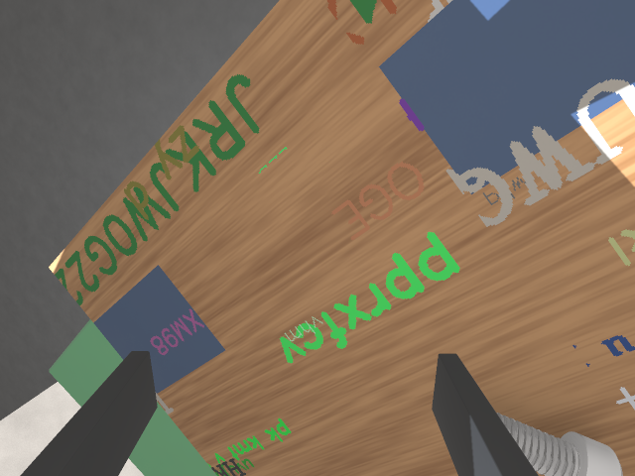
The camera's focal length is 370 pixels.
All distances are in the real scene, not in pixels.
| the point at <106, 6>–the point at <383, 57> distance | 1.251 m |
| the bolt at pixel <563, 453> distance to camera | 0.143 m |
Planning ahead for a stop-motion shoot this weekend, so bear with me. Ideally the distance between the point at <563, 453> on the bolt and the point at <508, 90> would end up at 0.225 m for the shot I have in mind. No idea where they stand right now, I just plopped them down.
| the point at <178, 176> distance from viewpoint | 0.178 m |
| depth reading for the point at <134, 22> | 1.037 m |
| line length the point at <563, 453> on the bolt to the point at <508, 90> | 0.138 m |
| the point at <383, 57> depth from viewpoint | 0.135 m |
